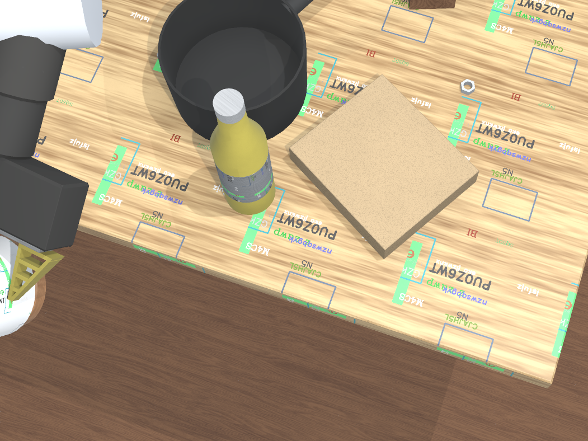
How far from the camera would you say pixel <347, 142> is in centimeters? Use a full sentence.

The camera depth at pixel <347, 142> is 115.9 cm.

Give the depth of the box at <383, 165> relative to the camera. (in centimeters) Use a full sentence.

The z-distance from the camera to the box at <383, 165> is 114.7 cm.

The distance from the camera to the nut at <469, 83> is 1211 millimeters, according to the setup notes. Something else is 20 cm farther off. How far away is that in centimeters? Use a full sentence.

Going by the figure you gave, it's 141.1 cm.

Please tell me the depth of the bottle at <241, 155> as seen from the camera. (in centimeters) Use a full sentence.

The range from the camera to the bottle at <241, 155> is 102.7 cm.

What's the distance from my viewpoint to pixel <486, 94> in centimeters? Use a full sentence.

The camera depth at pixel <486, 94> is 120.9 cm.

